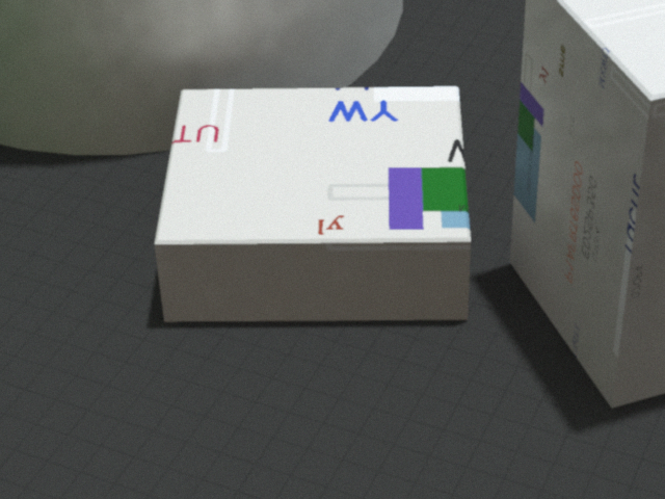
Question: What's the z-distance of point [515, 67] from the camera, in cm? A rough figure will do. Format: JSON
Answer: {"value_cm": 52}

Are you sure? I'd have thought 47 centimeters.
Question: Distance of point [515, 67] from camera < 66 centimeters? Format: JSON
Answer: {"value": true}

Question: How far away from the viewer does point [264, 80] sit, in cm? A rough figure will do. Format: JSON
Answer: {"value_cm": 48}

